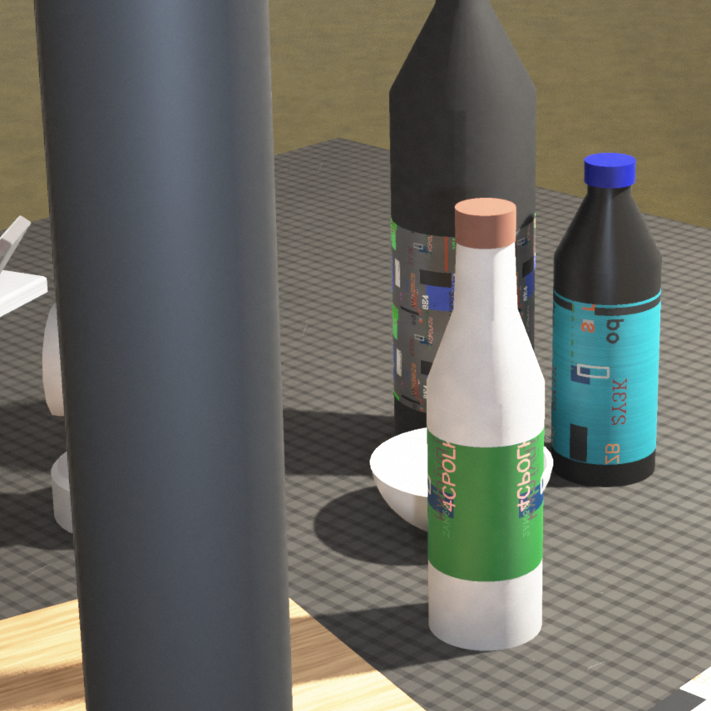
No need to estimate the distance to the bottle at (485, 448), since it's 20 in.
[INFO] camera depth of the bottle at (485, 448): 20 in
